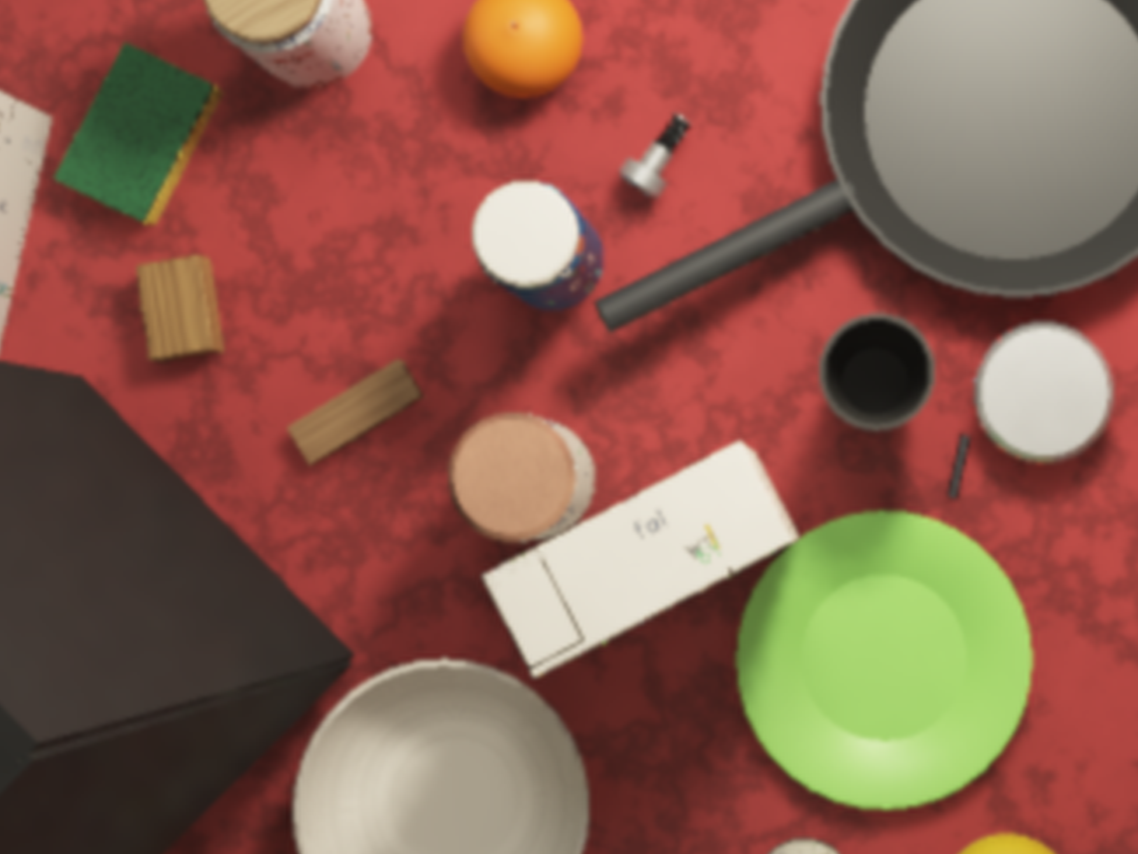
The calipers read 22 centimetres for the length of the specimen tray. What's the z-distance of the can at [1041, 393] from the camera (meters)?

1.46 m

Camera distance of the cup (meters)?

1.49 m

